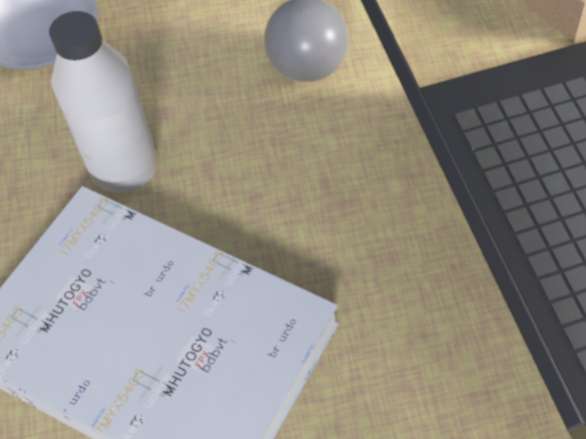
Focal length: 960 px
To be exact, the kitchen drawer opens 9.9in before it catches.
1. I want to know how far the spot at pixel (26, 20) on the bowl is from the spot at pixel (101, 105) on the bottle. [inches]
About 8.7in.
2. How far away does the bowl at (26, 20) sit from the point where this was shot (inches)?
About 31.9in.
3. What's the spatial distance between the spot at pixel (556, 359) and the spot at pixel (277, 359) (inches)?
About 7.2in.
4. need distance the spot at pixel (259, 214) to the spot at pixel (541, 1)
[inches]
About 11.8in.
